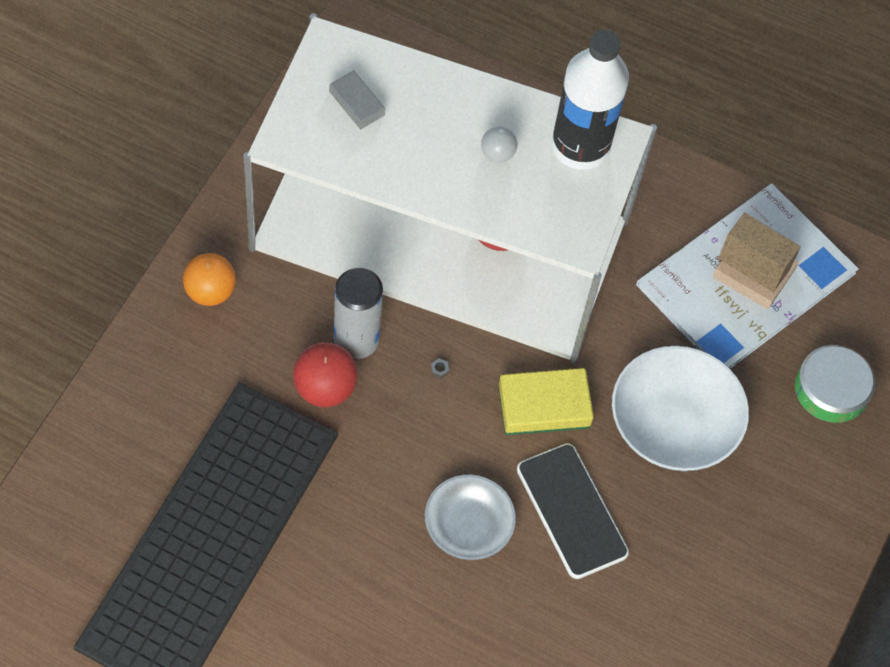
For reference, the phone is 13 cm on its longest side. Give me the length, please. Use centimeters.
13 cm
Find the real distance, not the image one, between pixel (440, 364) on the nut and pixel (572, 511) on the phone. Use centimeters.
20 cm
